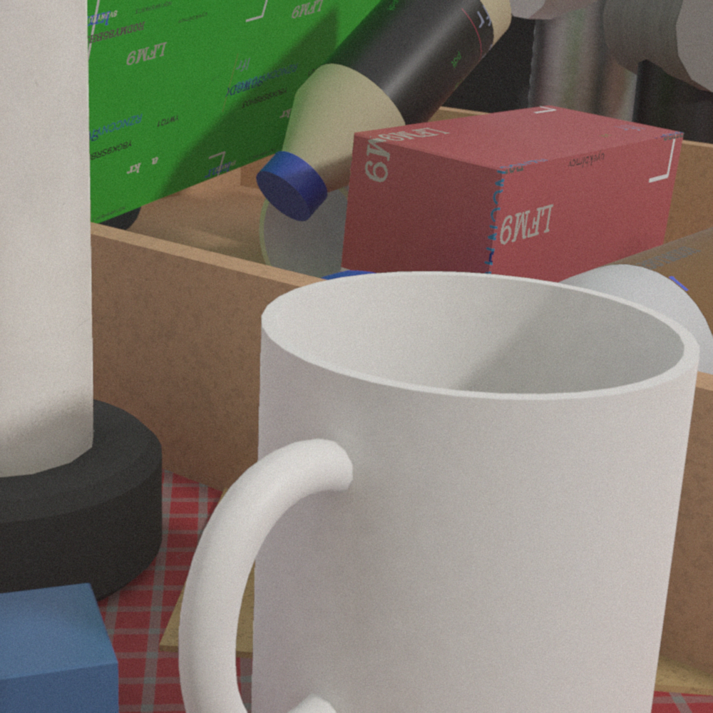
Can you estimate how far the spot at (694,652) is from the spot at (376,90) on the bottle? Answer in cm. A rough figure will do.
31 centimeters.

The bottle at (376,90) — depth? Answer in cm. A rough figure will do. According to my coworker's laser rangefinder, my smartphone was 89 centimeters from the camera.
57 centimeters.

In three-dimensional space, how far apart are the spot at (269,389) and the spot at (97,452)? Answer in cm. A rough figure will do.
12 centimeters.

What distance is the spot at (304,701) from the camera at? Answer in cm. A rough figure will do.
26 centimeters.

